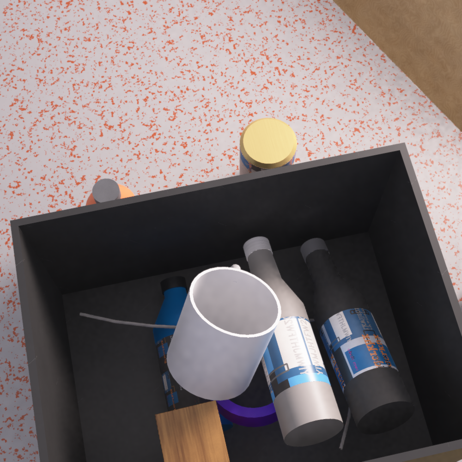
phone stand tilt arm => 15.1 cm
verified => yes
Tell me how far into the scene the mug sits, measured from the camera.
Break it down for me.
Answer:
Real size ≈ 8.8 cm
Endpoints: (181, 313), (263, 352)
Size in the image = √((263 - 181)² + (352 - 313)²) = 91 px
Focal length ≈ 830 px
Distance = focal length · real size / size in the image = 830 · 8.8 / 91 = 80.3 cm
